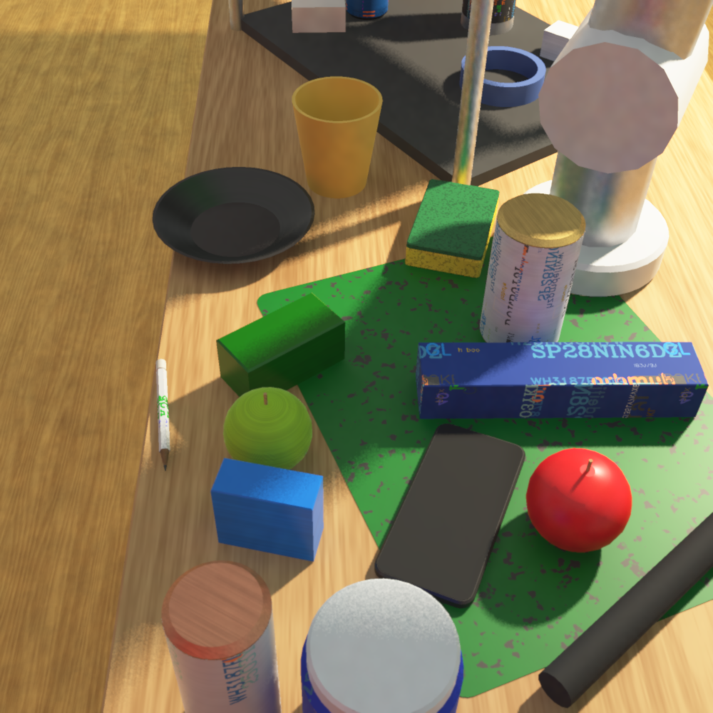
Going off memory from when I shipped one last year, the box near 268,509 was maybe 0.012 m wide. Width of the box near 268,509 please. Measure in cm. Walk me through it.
Distance from the camera ≈ 59.7 cm
Edge pixels: (212, 499), (323, 519)
Size in the image = sqrt((323 - 212)^2 + (519 - 499)^2) = 113 px
Focal length ≈ 920 px
Physical size = distance from the camera * size in the image / focal length = 59.7 * 113 / 920 = 7.3 cm
